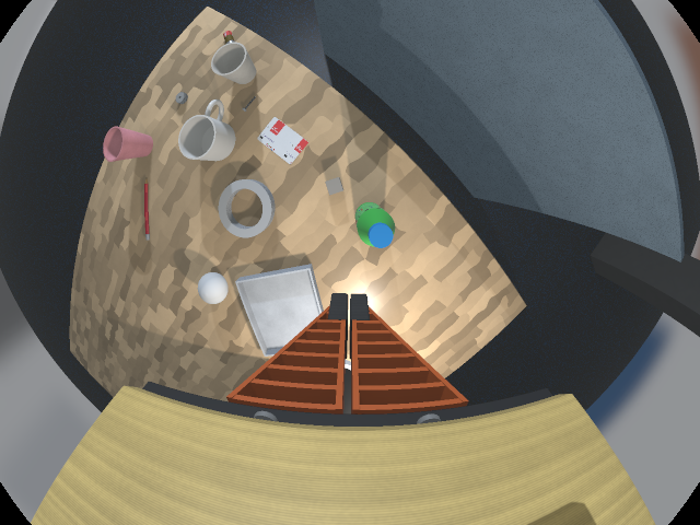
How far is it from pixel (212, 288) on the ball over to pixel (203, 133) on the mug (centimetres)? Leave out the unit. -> 30.9
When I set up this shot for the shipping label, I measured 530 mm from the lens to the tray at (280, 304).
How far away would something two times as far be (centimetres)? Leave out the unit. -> 106
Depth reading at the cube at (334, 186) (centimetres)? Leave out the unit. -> 43.3
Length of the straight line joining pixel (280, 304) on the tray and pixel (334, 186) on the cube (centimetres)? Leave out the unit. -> 27.1
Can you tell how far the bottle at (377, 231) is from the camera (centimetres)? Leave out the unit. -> 31.2
